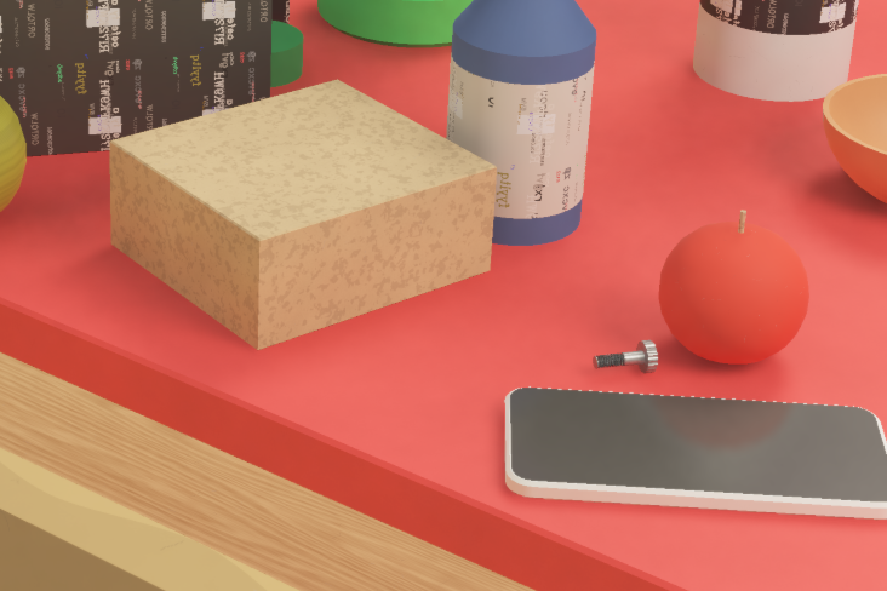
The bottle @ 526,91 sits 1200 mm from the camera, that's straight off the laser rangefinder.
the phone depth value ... 1036 mm.
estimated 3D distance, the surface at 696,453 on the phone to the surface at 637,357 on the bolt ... 87 mm.
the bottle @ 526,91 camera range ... 1200 mm.
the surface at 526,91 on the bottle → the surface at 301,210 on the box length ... 152 mm.
